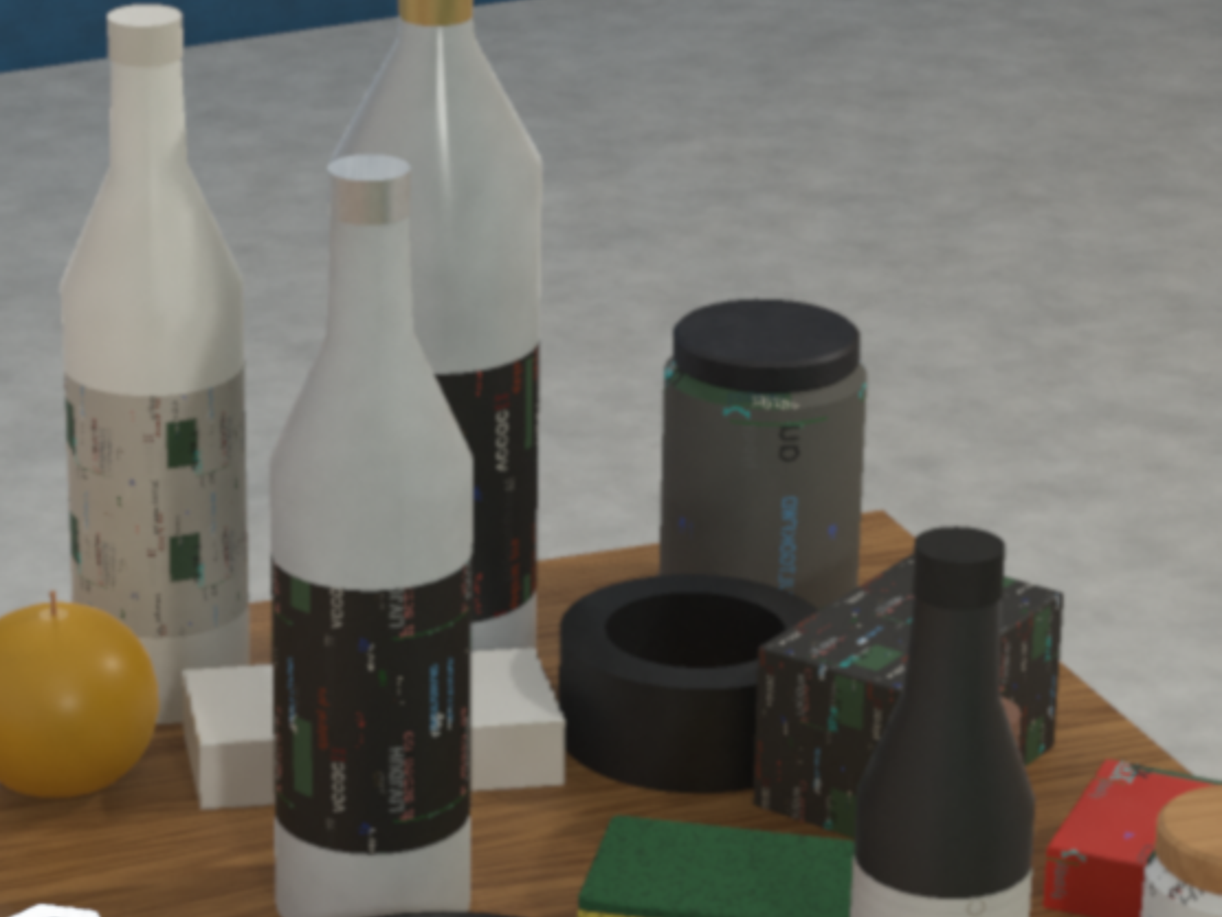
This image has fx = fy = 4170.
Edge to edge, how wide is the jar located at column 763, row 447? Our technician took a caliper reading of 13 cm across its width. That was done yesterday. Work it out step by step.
Real size = 13.0 cm (as stated)
No estimate is needed, so the answer is 13.0 cm.
